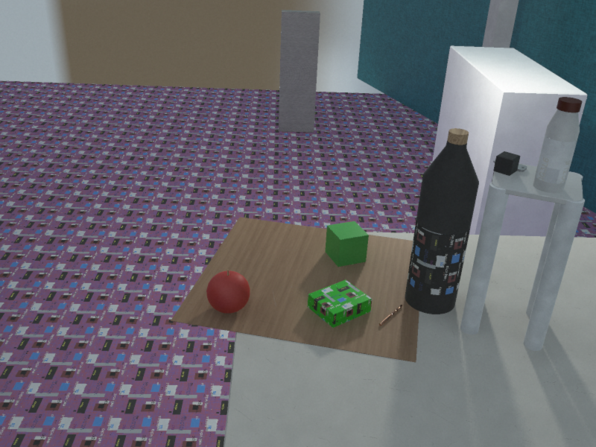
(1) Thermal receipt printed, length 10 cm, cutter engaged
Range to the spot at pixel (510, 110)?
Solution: It's roughly 207.1 cm from the lens.
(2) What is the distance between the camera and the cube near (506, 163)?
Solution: About 90.5 cm.
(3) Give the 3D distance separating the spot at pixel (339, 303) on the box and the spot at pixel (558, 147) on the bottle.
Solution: Somewhere around 41 cm.
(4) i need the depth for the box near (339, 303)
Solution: Around 100.1 cm.
